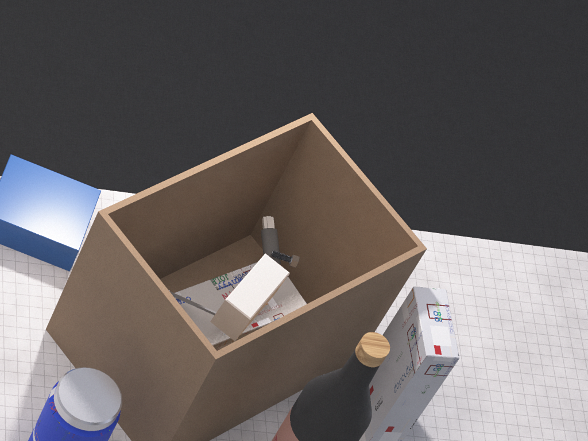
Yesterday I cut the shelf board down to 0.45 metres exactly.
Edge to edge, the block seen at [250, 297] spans 0.03 metres.
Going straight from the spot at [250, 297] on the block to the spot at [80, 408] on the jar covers 0.22 metres.
